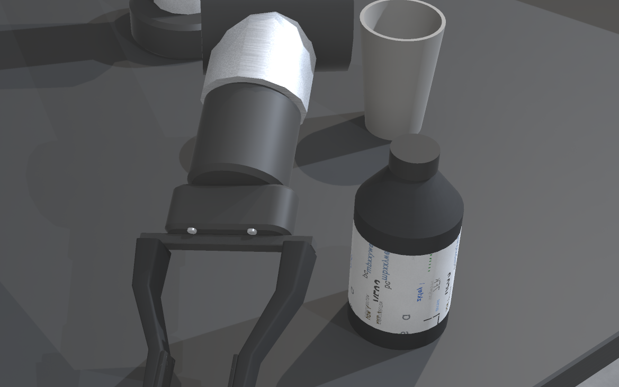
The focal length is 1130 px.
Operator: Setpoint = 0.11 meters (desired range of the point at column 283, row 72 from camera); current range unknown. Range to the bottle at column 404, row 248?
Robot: The camera is 0.679 meters from the bottle at column 404, row 248.
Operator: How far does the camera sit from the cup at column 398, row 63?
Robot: It's about 0.86 meters away.
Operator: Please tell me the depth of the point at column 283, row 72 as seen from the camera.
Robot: It's roughly 0.622 meters from the lens.
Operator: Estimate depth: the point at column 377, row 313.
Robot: 0.719 meters from the camera.
